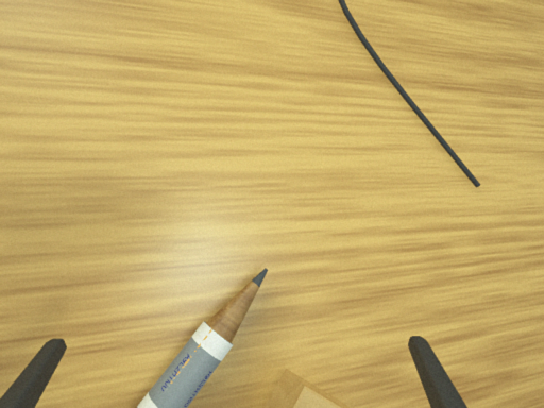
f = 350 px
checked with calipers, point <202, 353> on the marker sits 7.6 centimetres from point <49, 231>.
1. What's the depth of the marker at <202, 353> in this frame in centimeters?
Approx. 13.5 centimeters
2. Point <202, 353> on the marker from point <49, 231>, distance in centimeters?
7.6 centimeters
